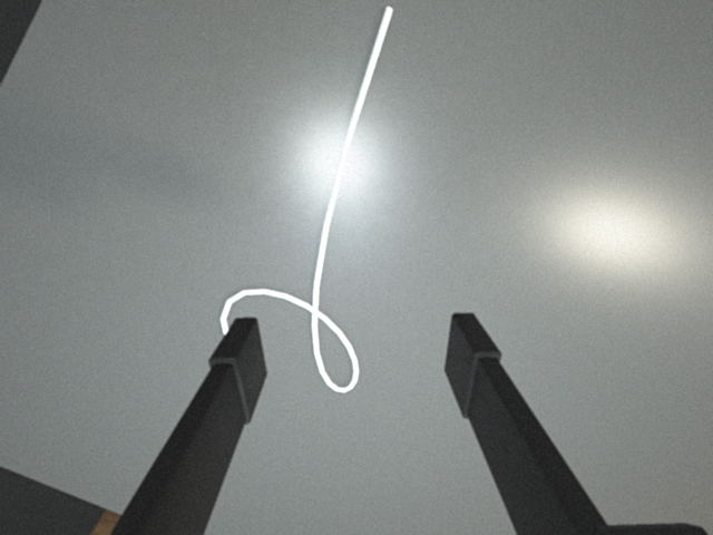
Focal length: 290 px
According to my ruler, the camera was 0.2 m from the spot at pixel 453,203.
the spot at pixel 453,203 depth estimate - 0.2 m
